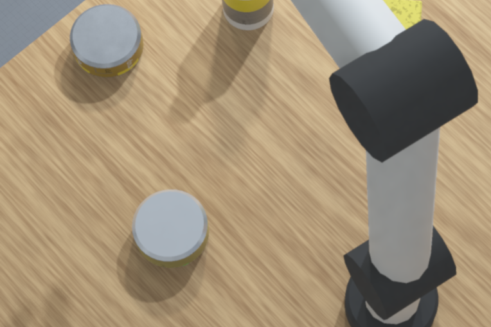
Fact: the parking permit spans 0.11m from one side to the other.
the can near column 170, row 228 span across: 0.08m.
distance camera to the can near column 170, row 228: 1.49m.
